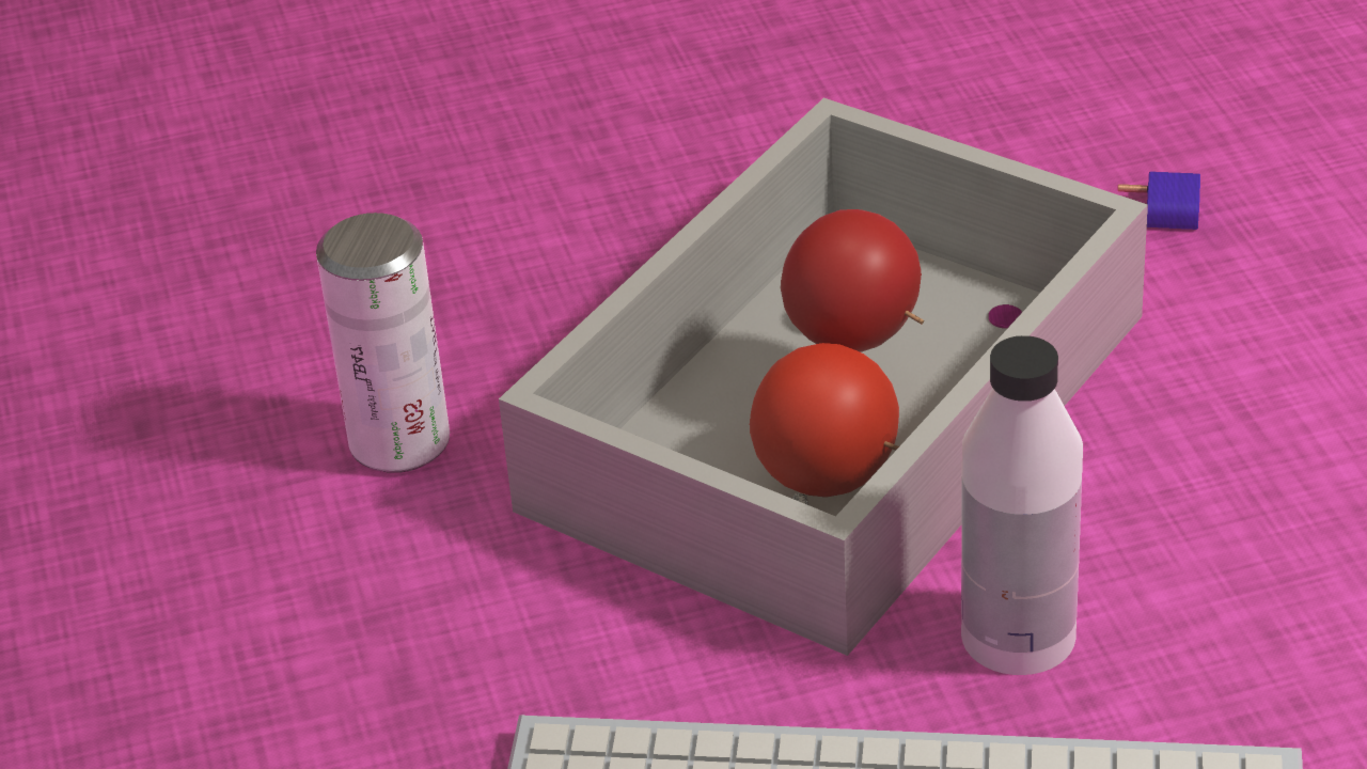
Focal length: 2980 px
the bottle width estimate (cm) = 5
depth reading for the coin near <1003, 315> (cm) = 161
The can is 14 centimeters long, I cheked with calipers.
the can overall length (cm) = 14
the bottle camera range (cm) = 135
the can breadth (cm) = 5
